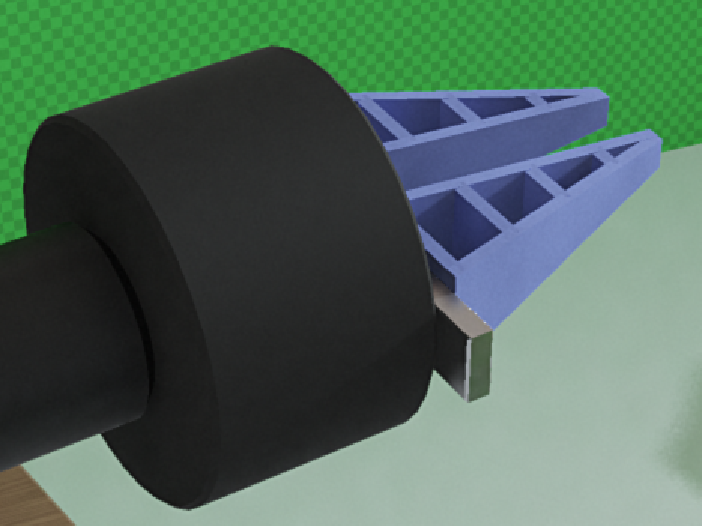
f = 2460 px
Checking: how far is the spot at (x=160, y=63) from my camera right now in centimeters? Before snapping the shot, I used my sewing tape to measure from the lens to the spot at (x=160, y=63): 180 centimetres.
180 centimetres.

